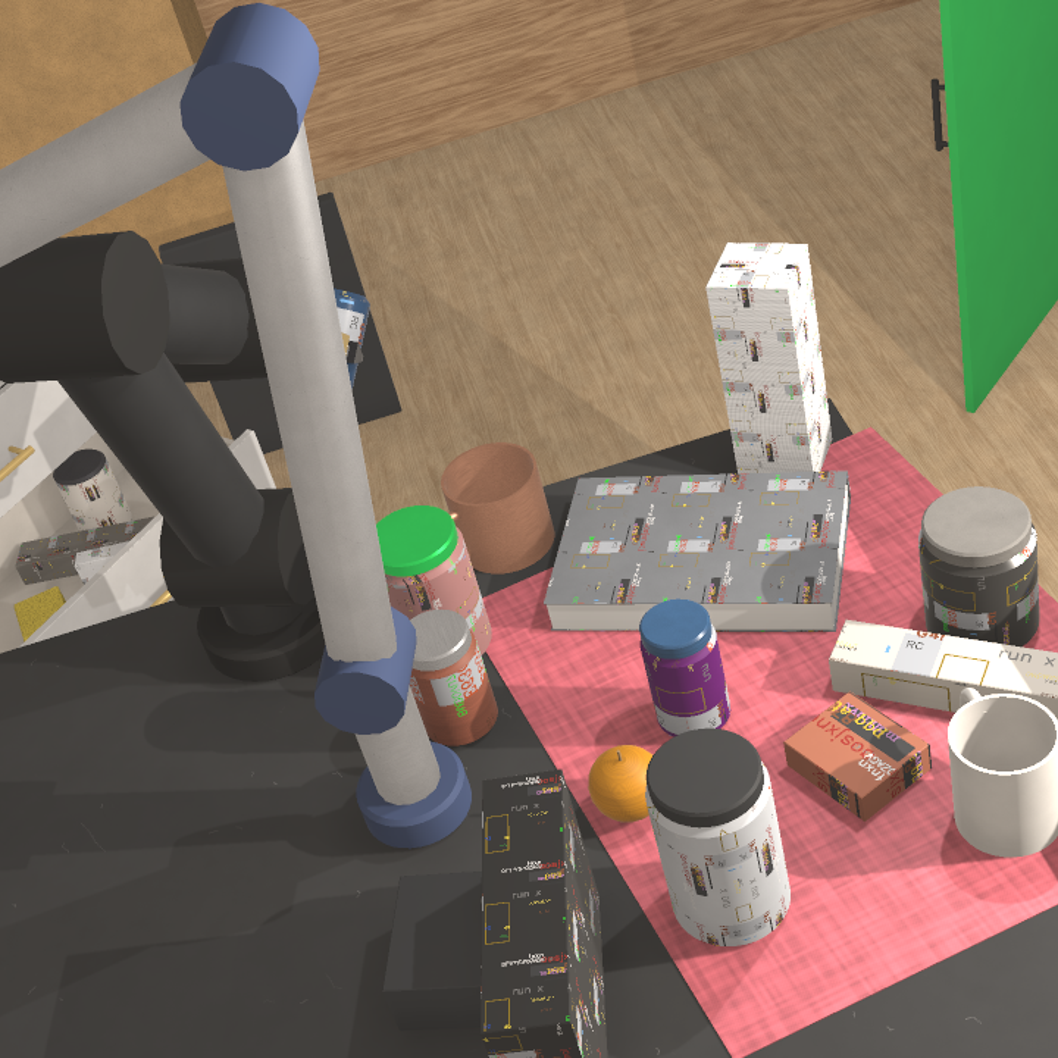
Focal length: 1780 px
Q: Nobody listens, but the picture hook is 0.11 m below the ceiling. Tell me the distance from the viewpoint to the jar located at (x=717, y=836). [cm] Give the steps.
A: Actual span ≈ 8.4 cm
Edge pixels: (658, 849), (778, 825)
Span in pixels = √((778 - 658)² + (849 - 825)²) = 122 px
Distance = focal length × actual span / span in pixels = 1780 × 8.4 / 122 = 122.6 cm
